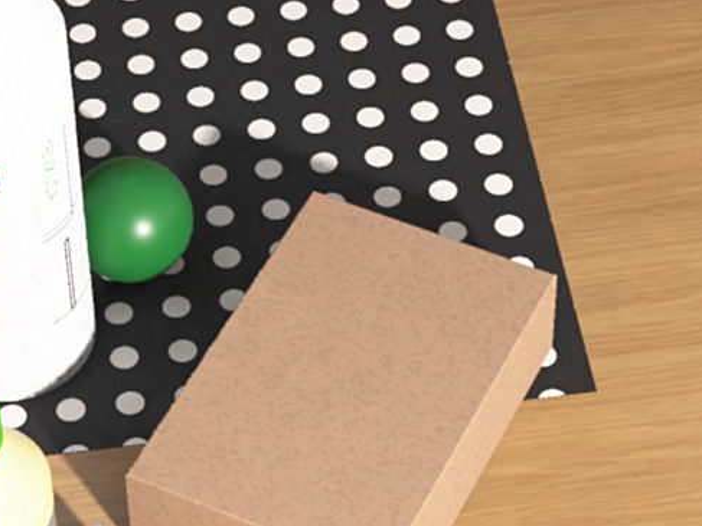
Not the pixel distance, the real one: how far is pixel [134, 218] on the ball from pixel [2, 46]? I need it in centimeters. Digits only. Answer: 16.8
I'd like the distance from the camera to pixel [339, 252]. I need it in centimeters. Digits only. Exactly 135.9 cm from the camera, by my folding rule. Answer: 135.9
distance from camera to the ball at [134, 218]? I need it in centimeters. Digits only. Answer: 137.4
